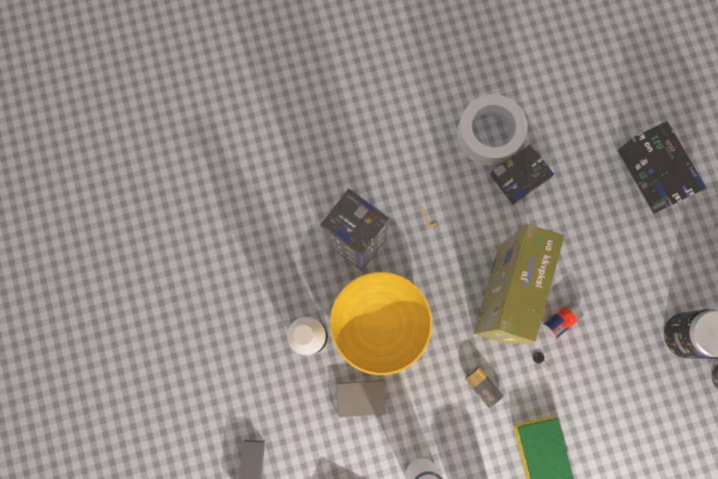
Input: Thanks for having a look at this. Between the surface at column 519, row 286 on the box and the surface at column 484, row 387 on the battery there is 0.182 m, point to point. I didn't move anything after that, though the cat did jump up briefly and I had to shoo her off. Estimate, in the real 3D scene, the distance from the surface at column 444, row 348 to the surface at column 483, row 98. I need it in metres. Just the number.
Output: 0.335
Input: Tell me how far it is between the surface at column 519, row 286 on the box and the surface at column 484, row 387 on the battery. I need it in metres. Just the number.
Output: 0.182
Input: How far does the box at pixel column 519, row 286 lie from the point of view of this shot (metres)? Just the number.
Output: 0.751
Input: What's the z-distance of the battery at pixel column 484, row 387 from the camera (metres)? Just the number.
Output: 0.871
